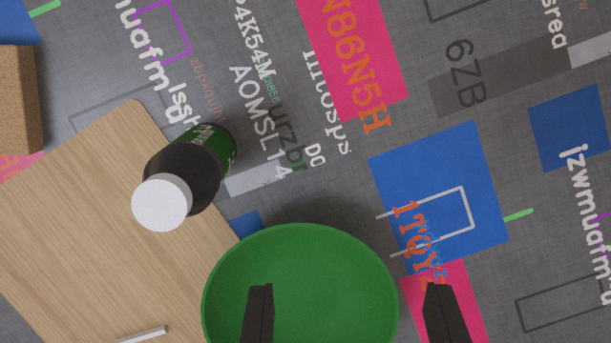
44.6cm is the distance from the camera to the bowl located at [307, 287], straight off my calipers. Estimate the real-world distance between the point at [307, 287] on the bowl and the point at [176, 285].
approx. 12.8cm
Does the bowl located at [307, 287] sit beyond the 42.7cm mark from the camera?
yes
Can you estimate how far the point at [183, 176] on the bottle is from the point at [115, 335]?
approx. 26.6cm
